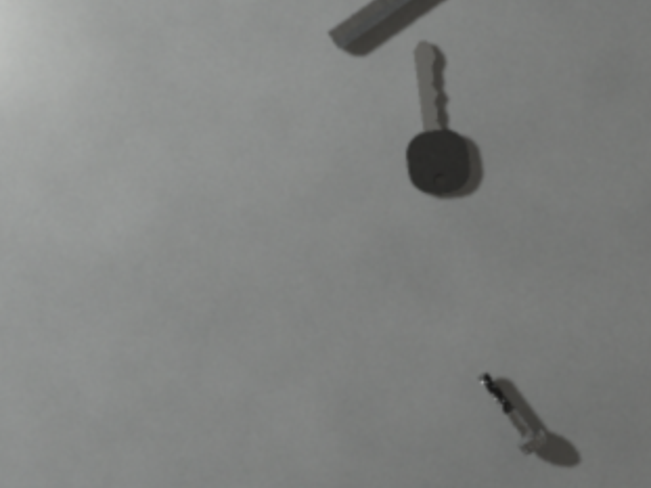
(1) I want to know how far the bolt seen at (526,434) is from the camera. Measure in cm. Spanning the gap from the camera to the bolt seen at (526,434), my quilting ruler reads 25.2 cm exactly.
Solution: 25.2 centimeters
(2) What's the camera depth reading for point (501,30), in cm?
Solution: 26.4 centimeters
